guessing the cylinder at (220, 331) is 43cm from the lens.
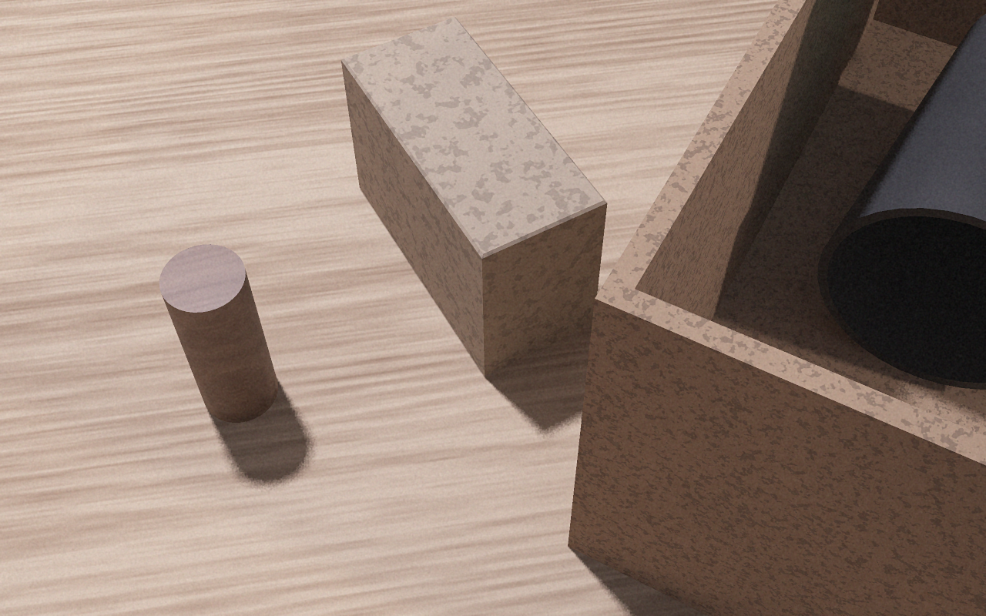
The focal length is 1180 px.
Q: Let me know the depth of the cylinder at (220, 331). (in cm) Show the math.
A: Physical size ≈ 2.2 cm
Opposite edges: (182, 346), (259, 320)
Apparent size = √((259 - 182)² + (346 - 320)²) = 81 px
Distance from the camera = focal length × physical size / apparent size = 1180 × 2.2 / 81 = 32.0 cm
